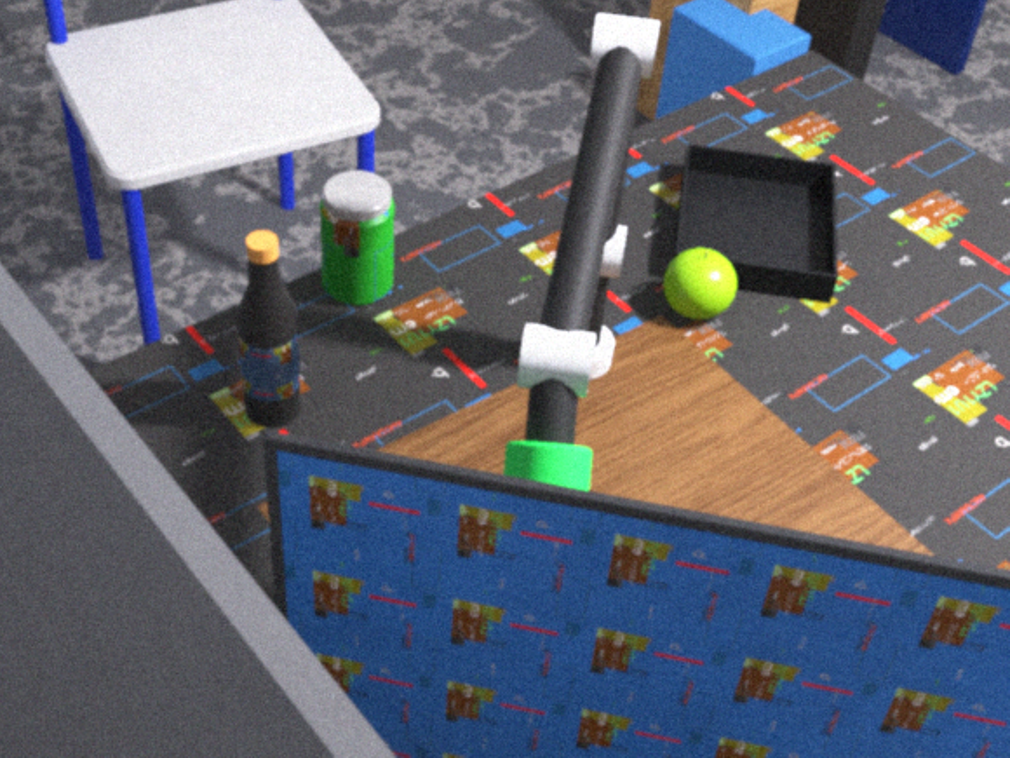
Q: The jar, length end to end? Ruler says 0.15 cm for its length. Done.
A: It looks closer to 0.15 m, so I'd double-check that 0.15 cm.
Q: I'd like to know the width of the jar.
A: approx. 0.08 m
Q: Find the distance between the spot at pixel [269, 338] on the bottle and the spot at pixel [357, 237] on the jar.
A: approx. 0.21 m
